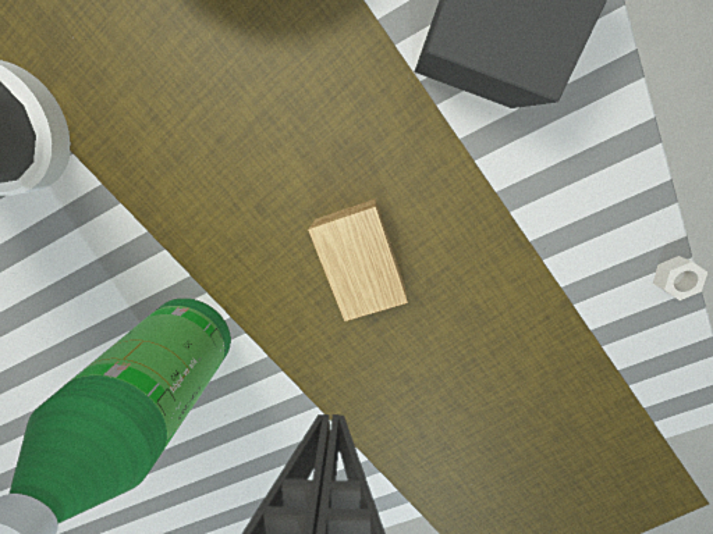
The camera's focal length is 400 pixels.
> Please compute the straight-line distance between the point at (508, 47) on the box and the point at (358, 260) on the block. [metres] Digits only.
0.148
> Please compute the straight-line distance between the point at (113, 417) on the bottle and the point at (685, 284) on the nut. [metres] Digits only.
0.383
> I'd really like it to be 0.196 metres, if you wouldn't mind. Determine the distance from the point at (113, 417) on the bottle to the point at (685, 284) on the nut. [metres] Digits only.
0.383
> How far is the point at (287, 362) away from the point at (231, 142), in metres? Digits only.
0.181
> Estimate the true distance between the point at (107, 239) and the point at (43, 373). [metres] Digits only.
0.152
